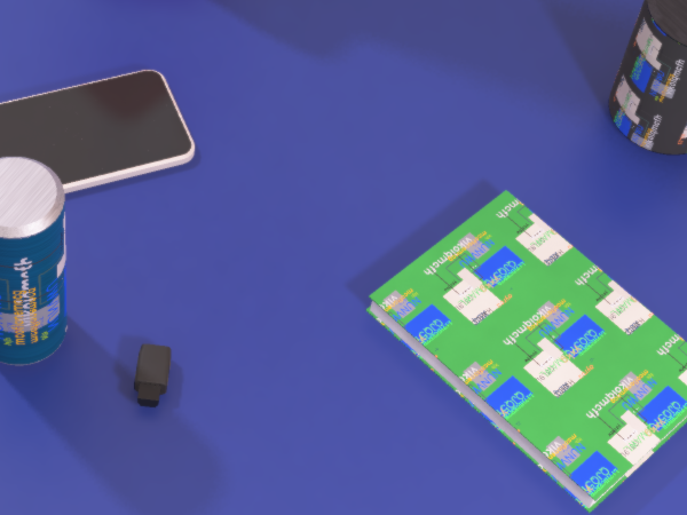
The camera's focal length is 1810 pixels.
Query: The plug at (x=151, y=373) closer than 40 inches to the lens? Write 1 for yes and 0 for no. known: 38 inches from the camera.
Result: 1
